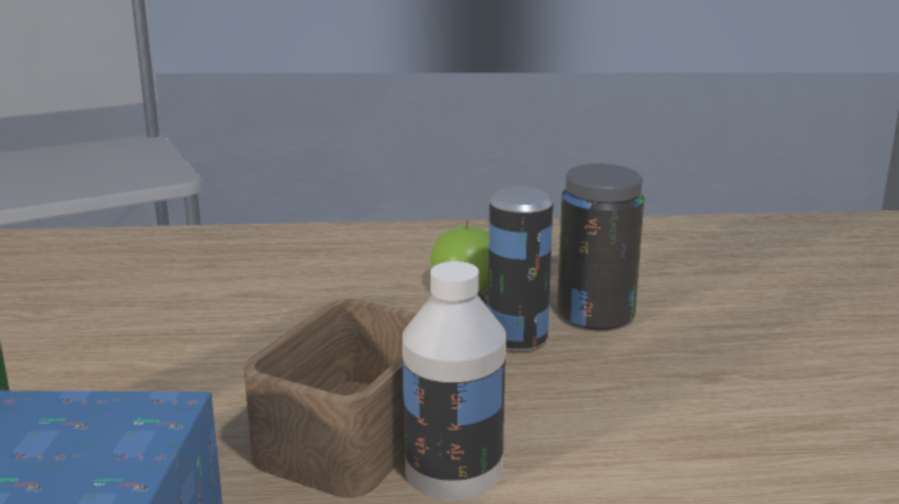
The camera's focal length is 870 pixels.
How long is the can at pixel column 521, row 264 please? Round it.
14cm
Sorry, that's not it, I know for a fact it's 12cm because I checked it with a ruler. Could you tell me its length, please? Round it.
12cm
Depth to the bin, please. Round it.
47cm
